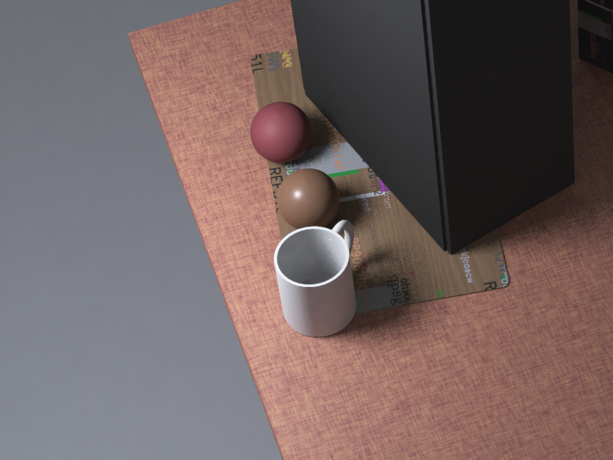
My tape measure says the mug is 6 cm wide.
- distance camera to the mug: 220 cm
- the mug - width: 6 cm
